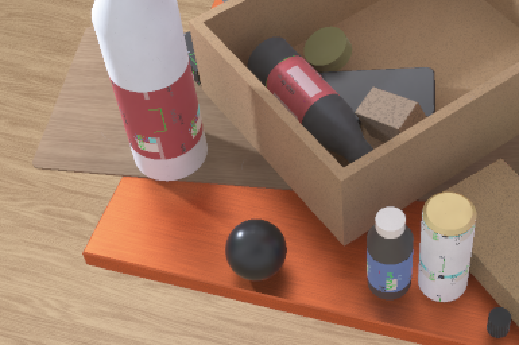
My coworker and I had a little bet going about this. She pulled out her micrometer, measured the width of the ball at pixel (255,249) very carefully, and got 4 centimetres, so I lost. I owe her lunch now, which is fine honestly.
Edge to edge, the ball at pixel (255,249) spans 4 centimetres.
